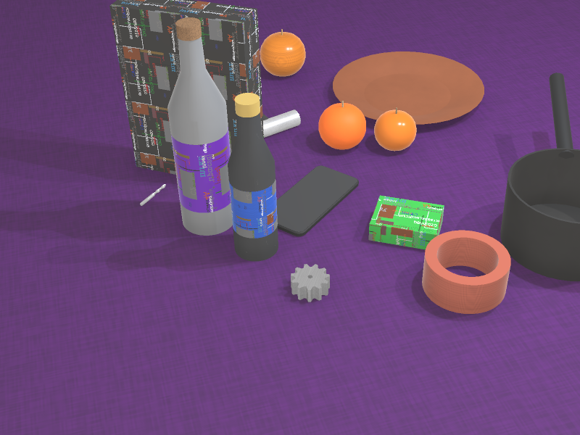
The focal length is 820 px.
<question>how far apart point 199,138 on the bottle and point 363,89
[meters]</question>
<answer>0.492 metres.</answer>
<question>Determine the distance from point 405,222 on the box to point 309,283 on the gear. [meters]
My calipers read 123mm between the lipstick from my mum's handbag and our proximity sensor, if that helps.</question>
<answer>0.171 metres.</answer>
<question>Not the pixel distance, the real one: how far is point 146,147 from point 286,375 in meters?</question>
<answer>0.479 metres.</answer>
